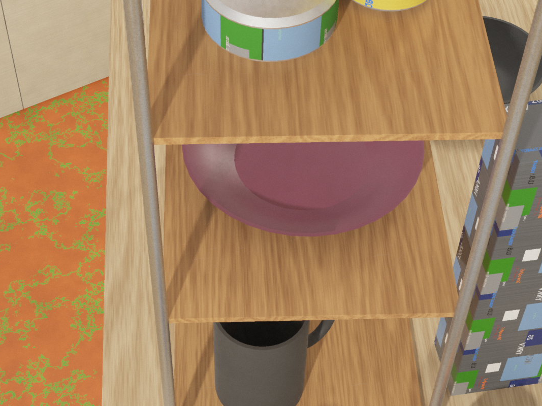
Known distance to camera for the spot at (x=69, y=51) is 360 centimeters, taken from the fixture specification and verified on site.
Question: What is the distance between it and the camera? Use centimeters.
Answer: 360

